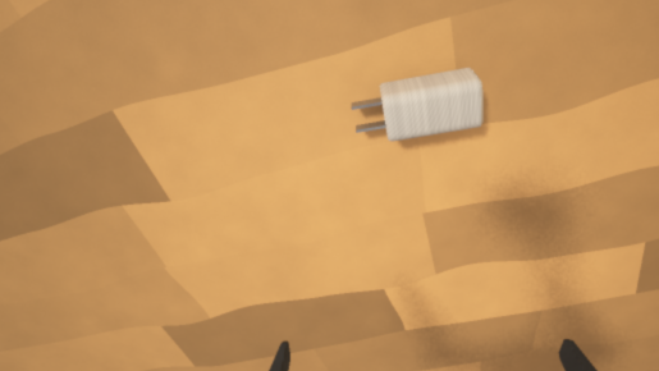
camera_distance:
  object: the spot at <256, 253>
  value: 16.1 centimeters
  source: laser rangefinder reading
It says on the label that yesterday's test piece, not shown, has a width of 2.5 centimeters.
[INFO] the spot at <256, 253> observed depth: 16.1 centimeters
